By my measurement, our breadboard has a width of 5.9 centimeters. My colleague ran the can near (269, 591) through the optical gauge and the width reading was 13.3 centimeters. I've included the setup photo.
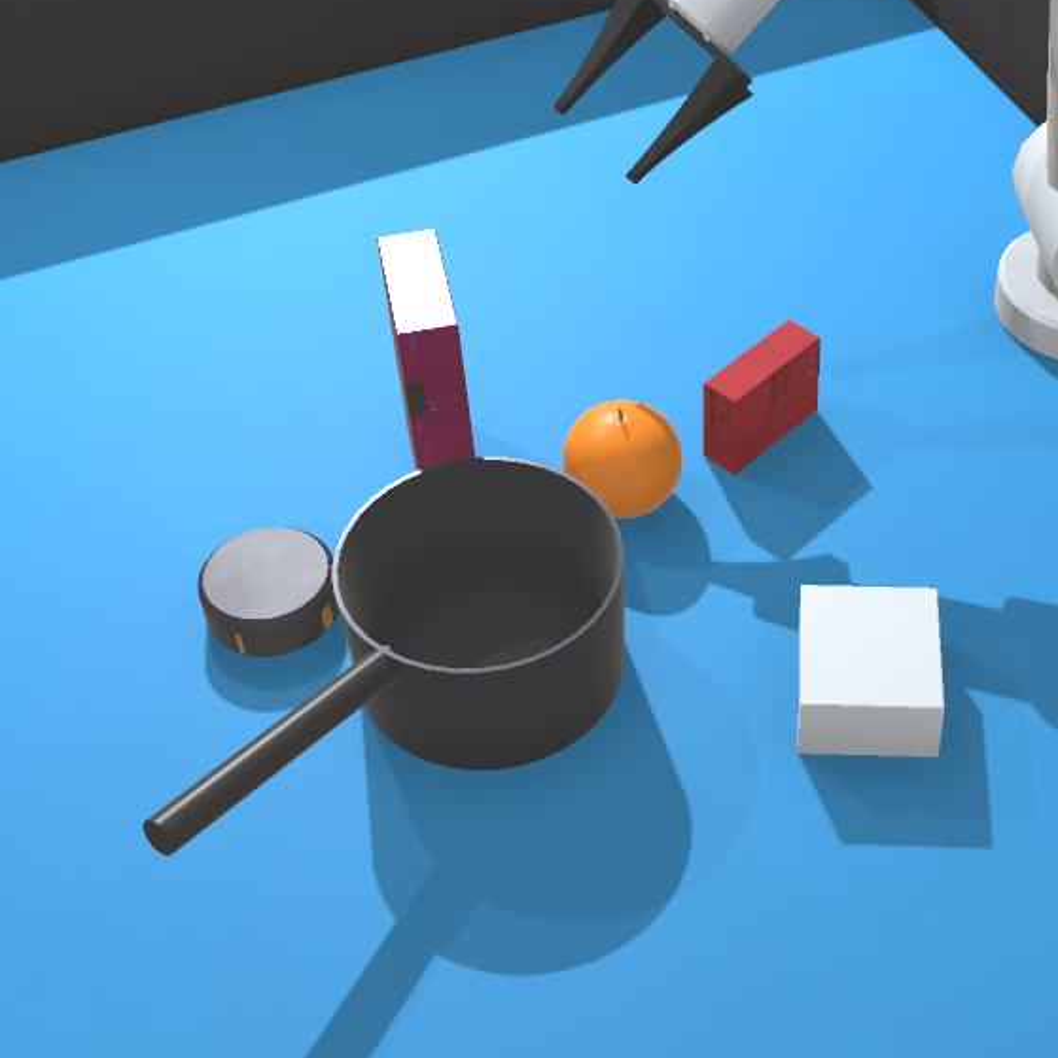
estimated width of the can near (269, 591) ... 13.3 centimeters.
